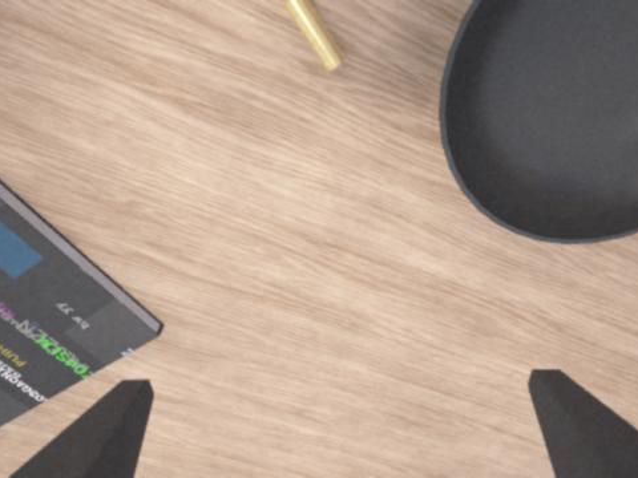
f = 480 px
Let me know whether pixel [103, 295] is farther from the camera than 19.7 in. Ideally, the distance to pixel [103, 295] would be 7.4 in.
No.
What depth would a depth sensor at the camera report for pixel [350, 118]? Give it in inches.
10.8 in.
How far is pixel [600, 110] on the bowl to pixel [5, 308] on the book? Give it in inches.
15.7 in.
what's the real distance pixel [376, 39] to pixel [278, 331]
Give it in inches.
8.5 in.
